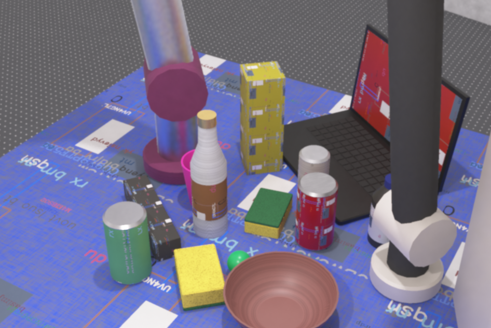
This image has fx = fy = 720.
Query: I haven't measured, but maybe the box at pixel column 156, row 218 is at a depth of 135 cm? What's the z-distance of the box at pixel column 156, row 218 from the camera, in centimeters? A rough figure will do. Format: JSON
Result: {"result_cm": 121}
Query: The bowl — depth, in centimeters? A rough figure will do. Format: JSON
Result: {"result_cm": 112}
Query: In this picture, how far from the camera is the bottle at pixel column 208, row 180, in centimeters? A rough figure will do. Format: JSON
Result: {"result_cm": 116}
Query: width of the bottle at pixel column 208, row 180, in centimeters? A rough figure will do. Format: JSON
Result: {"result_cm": 6}
